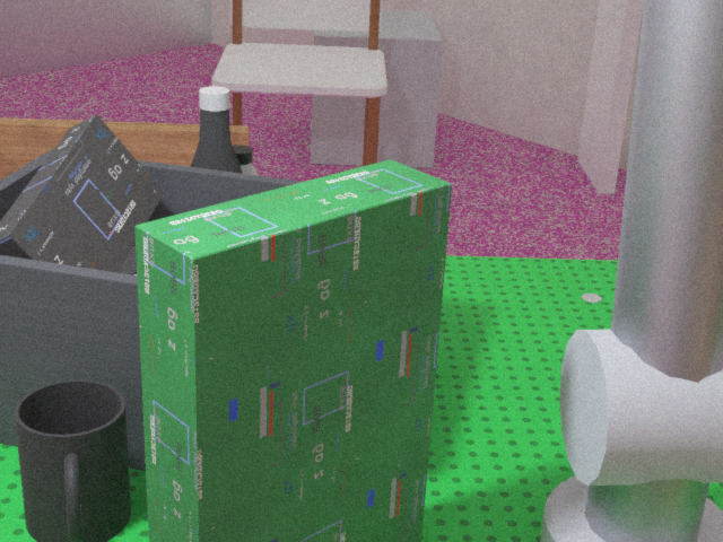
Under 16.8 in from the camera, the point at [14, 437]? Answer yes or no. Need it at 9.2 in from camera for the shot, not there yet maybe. no
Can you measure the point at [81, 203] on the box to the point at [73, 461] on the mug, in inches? Around 10.5 in.
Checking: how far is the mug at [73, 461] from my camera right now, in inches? Roughly 29.8 in.
